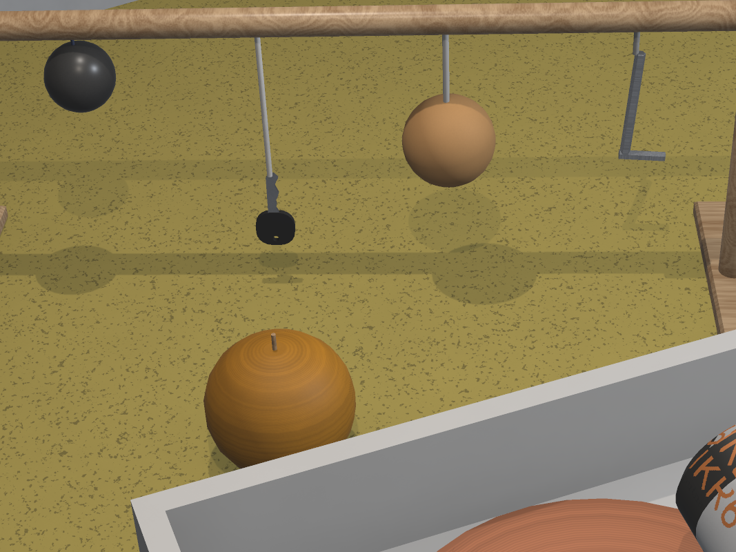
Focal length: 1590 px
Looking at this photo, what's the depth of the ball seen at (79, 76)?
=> approximately 930mm
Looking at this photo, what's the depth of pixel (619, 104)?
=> approximately 1205mm
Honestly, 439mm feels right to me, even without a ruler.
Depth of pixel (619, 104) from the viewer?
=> approximately 1205mm
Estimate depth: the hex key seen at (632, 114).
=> approximately 945mm
